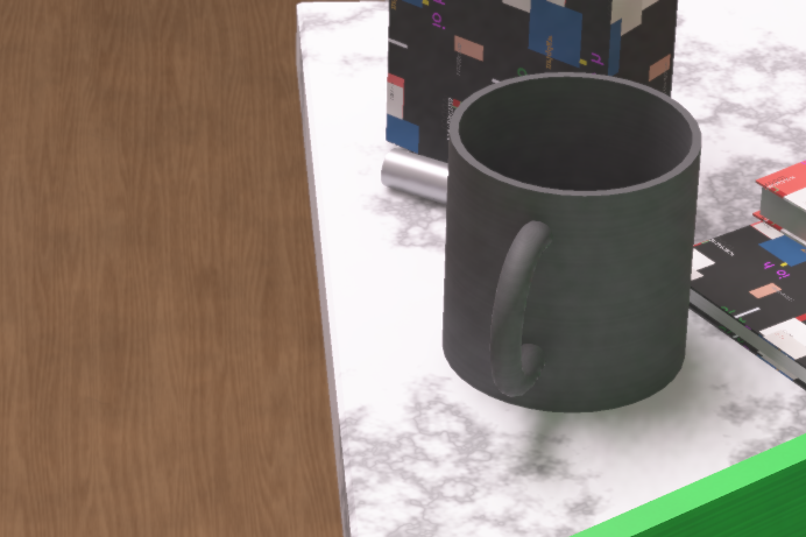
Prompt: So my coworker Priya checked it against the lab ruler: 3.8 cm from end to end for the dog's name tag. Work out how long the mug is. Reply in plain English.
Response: The longest visible dimension of the mug is 11.5 cm.

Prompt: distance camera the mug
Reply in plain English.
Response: The z-distance from the camera to the mug is 112.2 cm.

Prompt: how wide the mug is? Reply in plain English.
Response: The true width of the mug is 8 cm.

